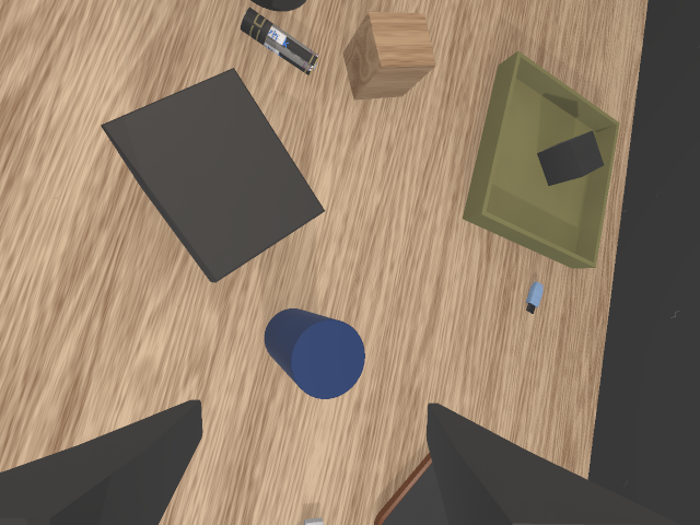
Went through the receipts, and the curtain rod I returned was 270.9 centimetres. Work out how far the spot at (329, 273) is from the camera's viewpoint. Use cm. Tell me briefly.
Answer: 24.9 centimetres, roughly.
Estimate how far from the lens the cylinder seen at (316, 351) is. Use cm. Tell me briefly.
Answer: Looks like 16.5 centimetres.
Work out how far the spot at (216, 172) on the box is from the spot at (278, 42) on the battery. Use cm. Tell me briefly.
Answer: Approximately 14.1 centimetres.
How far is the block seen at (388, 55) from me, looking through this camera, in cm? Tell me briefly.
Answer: That's 22.3 centimetres.
